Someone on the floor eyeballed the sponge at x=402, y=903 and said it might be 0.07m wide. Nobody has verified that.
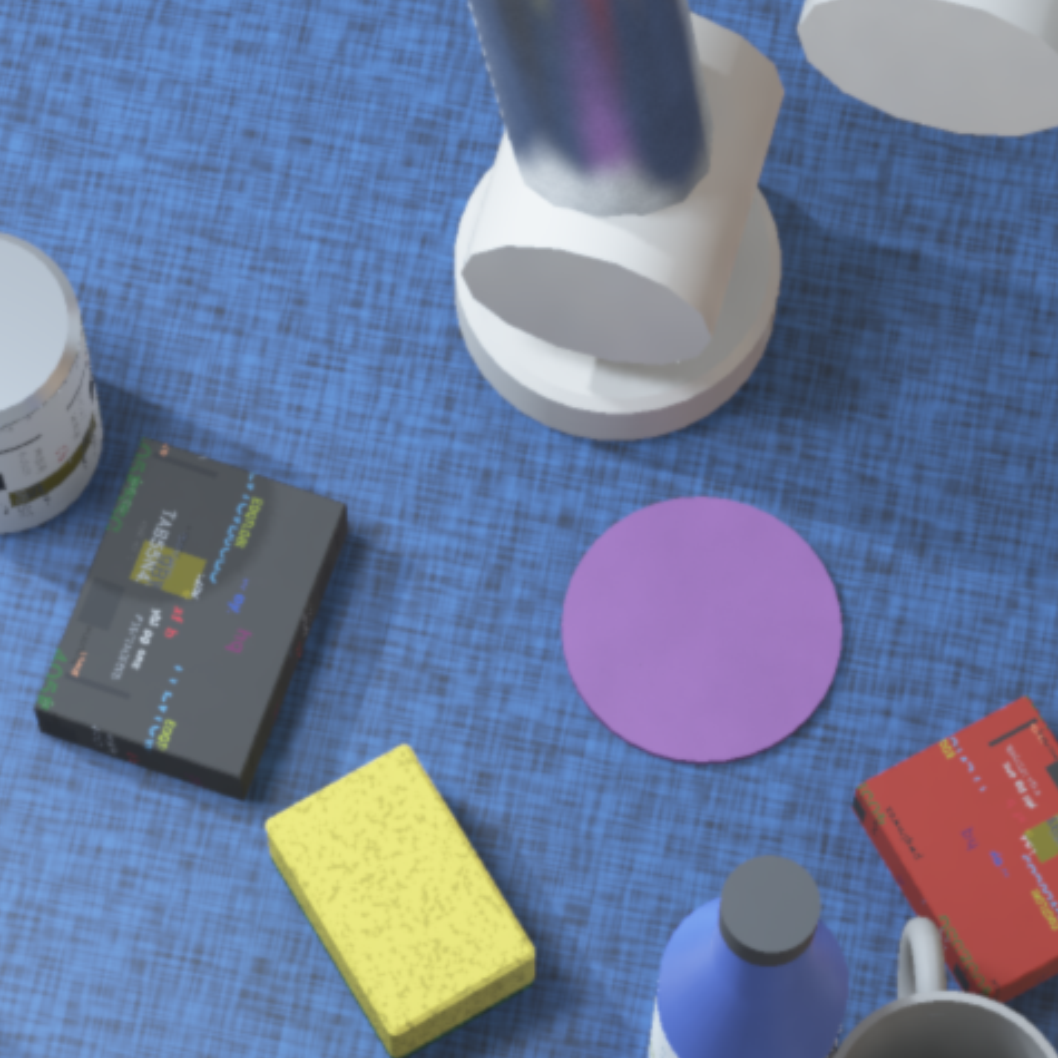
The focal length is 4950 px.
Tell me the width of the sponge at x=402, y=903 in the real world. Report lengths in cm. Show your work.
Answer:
Distance from the camera ~ 167.9 cm
Edge pixels: (324, 948), (475, 858)
Size in the image = sqrt((475 - 324)**2 + (948 - 858)**2) = 176 px
Real size = distance from the camera * size in the image / focal length = 167.9 * 176 / 4950 = 6.0 cm
